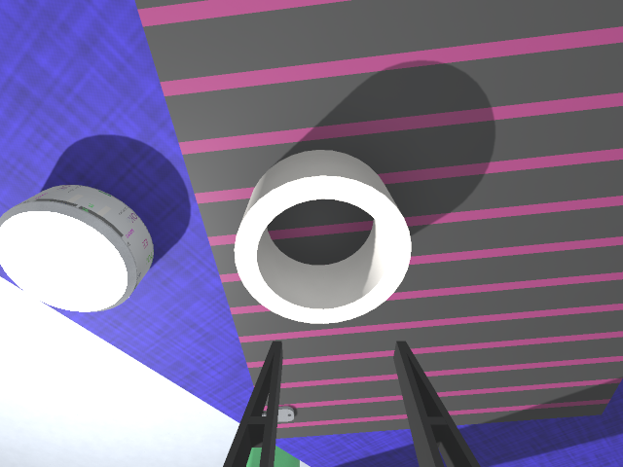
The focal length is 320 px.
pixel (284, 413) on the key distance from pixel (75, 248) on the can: 10 inches.
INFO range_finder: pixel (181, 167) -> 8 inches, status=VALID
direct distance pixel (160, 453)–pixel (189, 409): 18 inches.
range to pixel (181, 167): 8 inches.
